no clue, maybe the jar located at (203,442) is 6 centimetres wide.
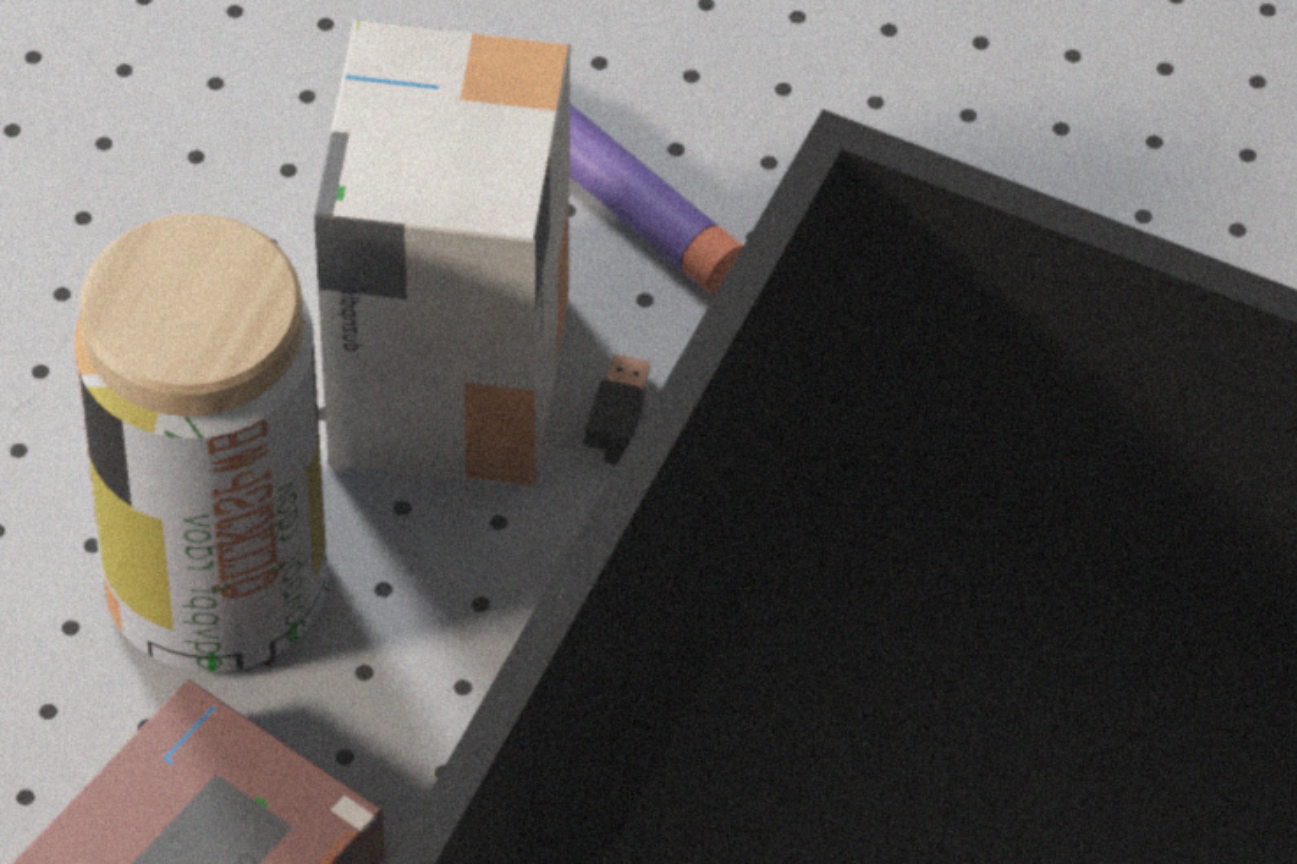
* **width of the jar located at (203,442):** 7 centimetres
